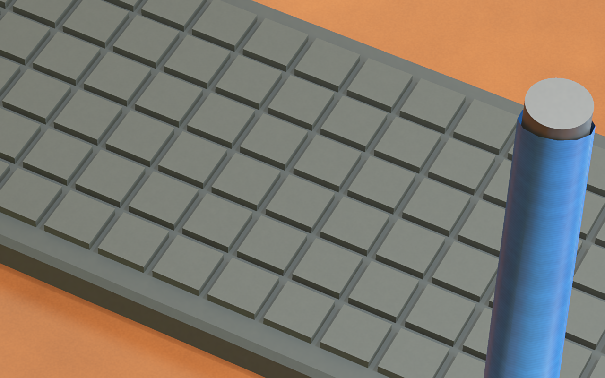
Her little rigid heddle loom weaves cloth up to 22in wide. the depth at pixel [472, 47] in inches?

33.8in

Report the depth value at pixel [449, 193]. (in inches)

31.2in

